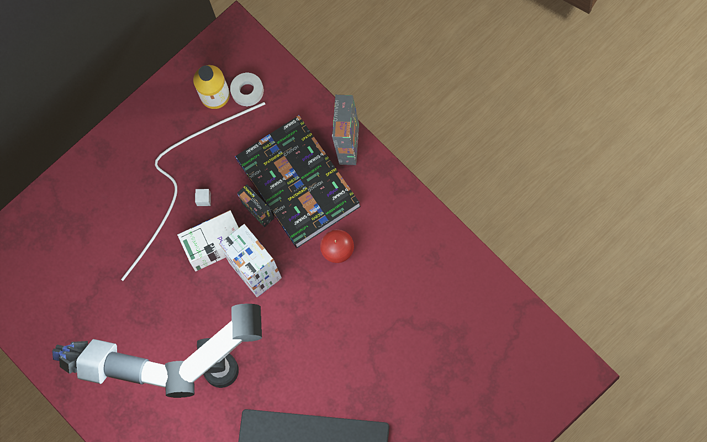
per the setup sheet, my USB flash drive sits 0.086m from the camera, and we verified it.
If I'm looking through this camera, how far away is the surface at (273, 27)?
~4.89m
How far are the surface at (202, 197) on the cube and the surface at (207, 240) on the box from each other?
~0.12m
